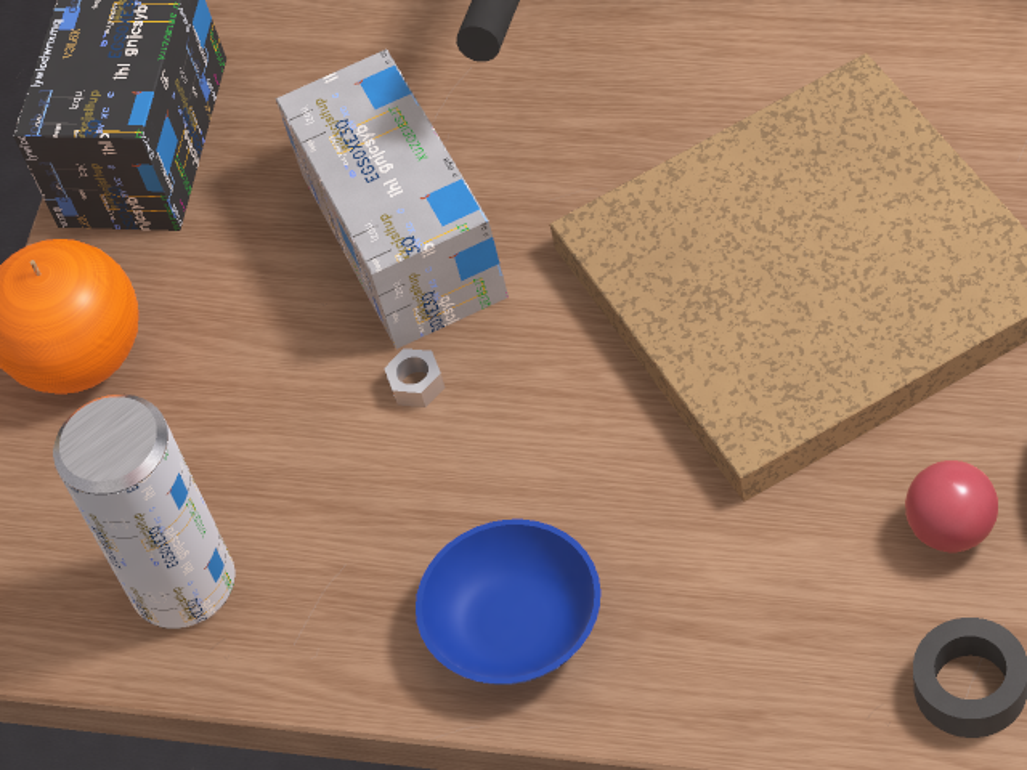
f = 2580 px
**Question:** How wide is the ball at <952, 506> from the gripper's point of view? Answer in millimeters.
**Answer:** Close to 42 millimetres.

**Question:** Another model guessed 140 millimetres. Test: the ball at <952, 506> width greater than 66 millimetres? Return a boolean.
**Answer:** False

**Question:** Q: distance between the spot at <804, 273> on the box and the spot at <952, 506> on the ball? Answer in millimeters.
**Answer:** Straight line: 163 millimetres.

